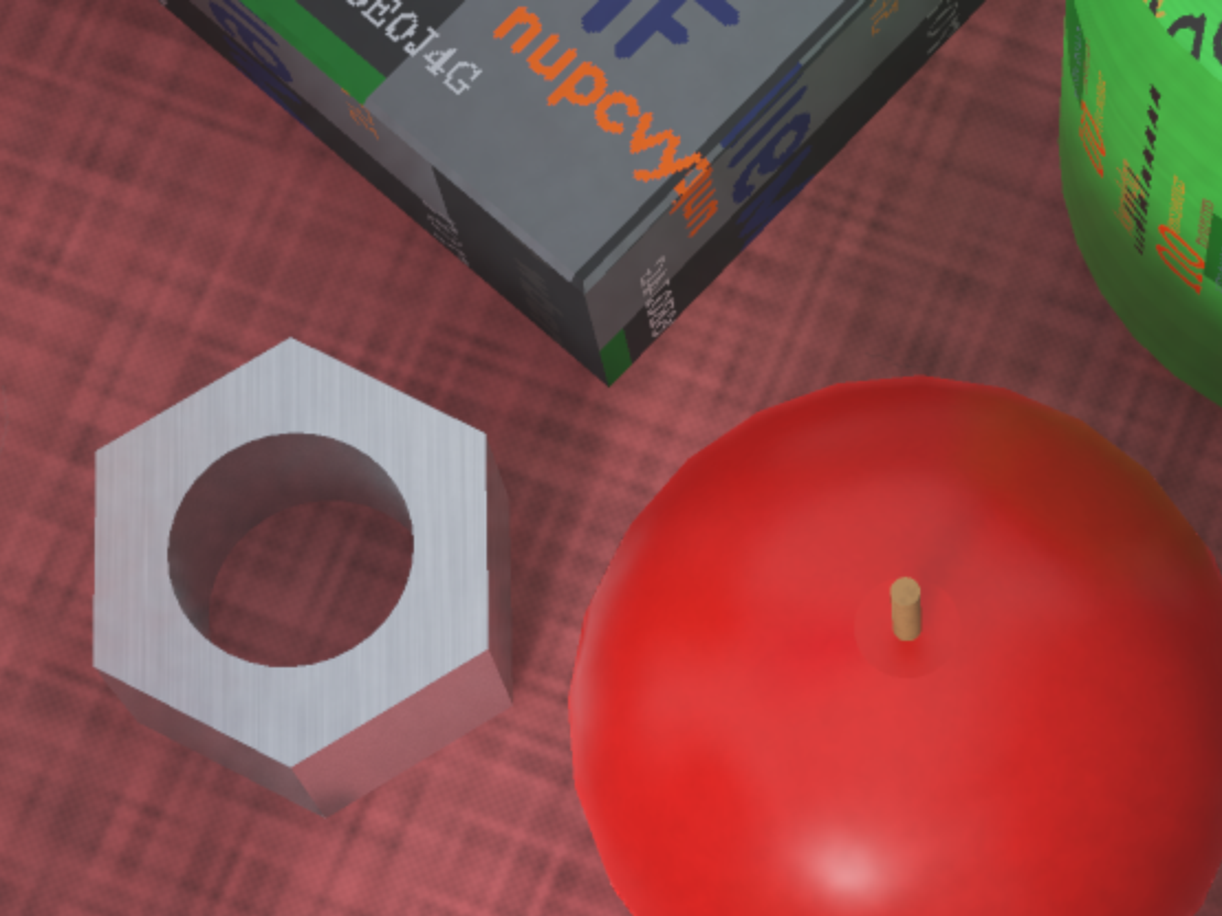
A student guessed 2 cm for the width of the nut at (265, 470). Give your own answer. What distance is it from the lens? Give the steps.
Physical span ≈ 4.3 cm
Edge pixels: (115, 690), (497, 466)
Span in the image = √((497 − 115)² + (690 − 466)²) = 443 px
Focal length ≈ 3710 px
Depth = focal length × physical span / span in the image = 3710 × 4.3 / 443 = 36.0 cm
